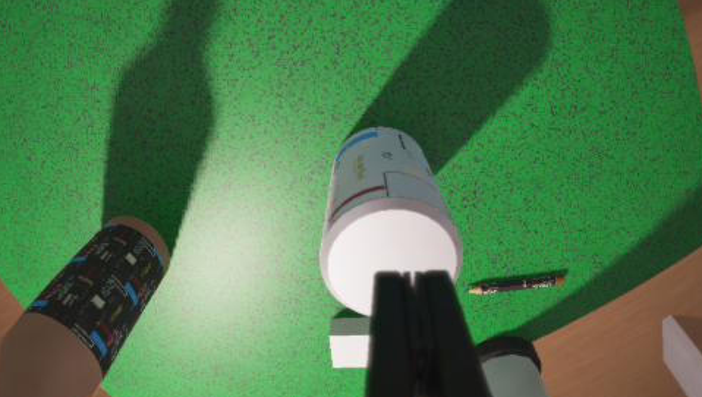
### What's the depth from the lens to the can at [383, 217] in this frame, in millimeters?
The distance from the camera to the can at [383, 217] is 174 mm.

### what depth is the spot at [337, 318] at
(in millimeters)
The spot at [337, 318] has a depth from the camera of 353 mm.

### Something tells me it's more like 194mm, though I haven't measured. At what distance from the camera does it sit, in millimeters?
The distance between the lens and the spot at [337, 318] is 353 mm.

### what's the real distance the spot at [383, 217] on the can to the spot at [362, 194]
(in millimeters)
As the crow flies, the spot at [383, 217] on the can to the spot at [362, 194] is 16 mm.

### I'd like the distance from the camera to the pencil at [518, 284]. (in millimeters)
The pencil at [518, 284] has a depth from the camera of 327 mm.

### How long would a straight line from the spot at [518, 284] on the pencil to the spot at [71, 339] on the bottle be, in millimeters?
The spot at [518, 284] on the pencil and the spot at [71, 339] on the bottle are 330 mm apart.

